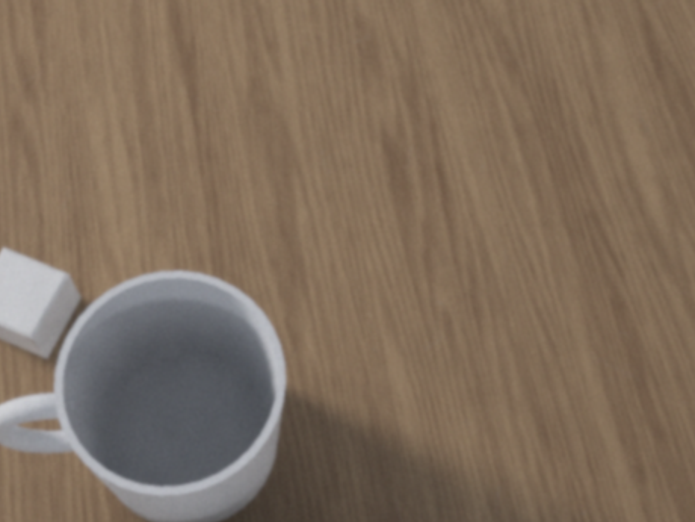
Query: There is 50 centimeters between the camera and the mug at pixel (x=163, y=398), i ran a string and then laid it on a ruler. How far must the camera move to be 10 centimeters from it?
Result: Going by the figure you gave, it's 40 centimeters.
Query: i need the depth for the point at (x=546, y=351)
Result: That's 53.9 centimeters.
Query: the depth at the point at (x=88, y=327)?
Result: That's 39.5 centimeters.
